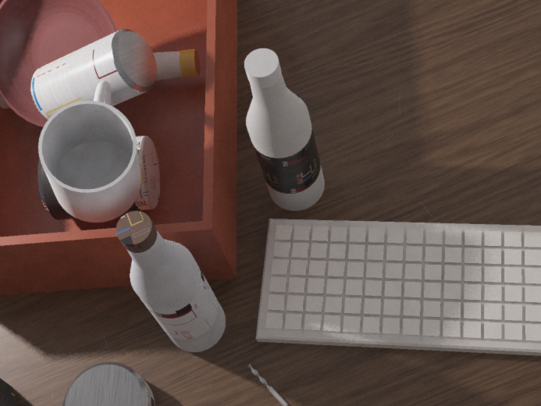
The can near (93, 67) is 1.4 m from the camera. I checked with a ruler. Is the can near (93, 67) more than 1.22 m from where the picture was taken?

yes

